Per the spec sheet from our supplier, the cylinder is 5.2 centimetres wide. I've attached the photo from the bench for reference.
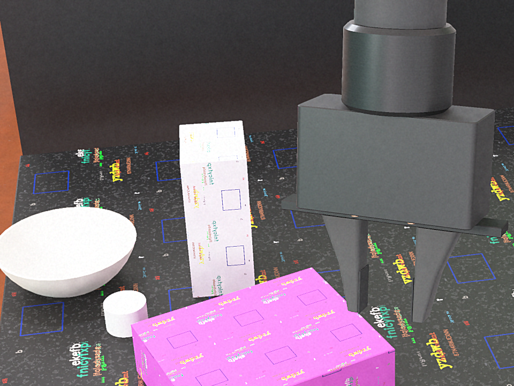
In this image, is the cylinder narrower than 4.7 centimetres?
no
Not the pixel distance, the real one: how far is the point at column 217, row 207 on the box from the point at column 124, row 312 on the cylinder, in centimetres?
about 17.6 centimetres
